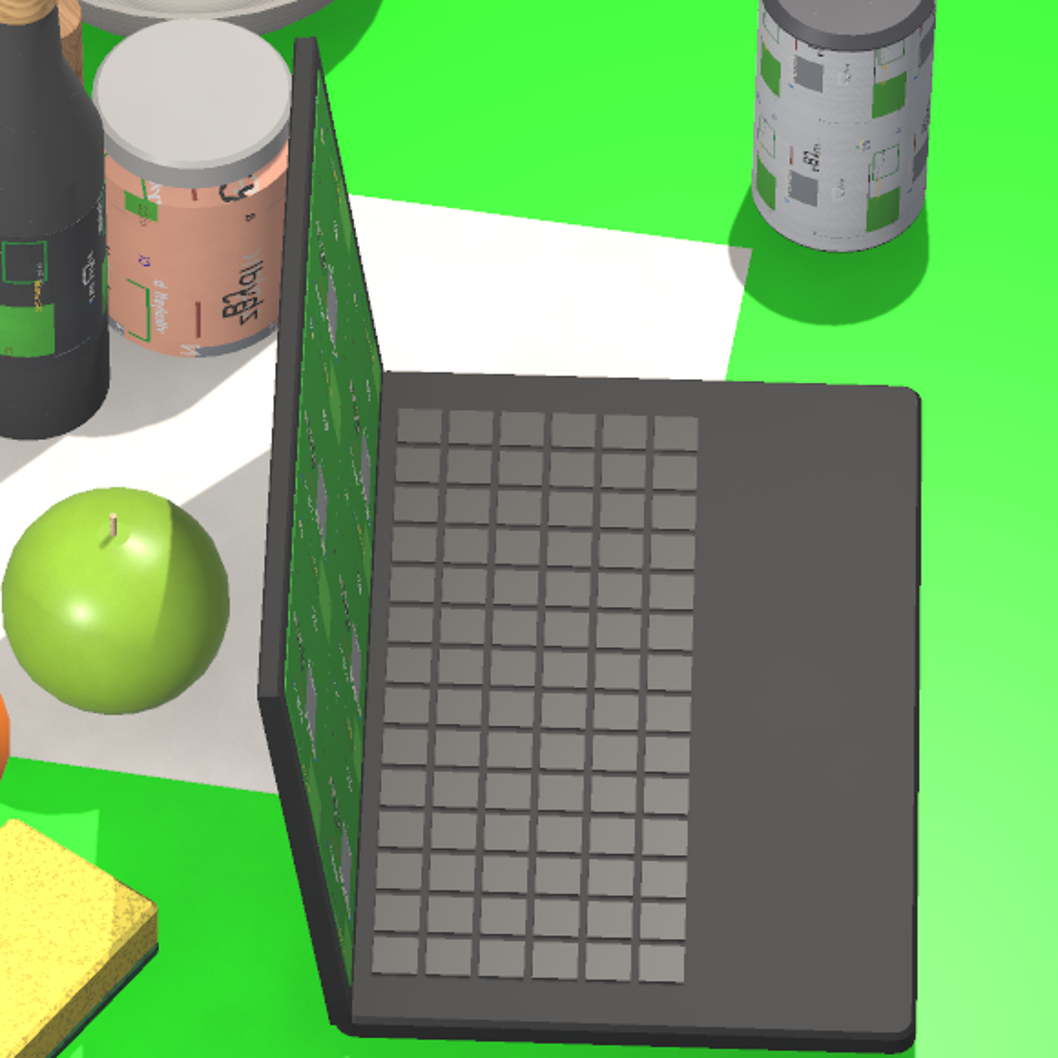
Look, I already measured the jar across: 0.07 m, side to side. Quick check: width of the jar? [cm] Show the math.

True span ≈ 7.0 cm, as given
So the width is 7.0 cm.
